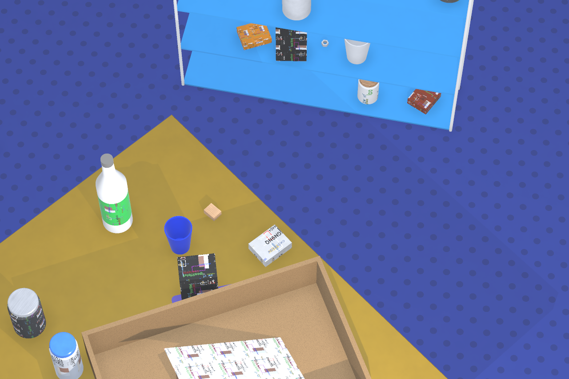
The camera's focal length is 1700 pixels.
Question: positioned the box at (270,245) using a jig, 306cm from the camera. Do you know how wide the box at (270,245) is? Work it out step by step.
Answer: Distance = 306.0 cm (given)
Opposite edges: (255, 256), (284, 234)
Apparent size = sqrt((284 - 255)**2 + (256 - 234)**2) = 36 px
Real size = distance * apparent size / focal length = 306.0 * 36 / 1700 = 6.5 cm
